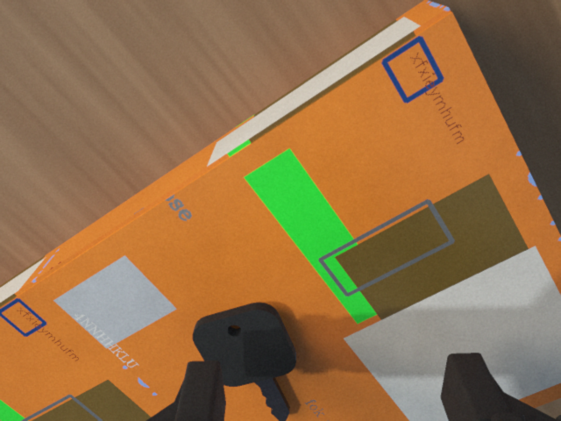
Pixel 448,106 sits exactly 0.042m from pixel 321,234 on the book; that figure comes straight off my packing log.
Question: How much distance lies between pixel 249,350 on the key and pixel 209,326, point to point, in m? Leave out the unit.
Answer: 0.013

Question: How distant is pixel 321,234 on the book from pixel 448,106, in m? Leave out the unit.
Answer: 0.042

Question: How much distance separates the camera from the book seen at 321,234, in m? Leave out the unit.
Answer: 0.121

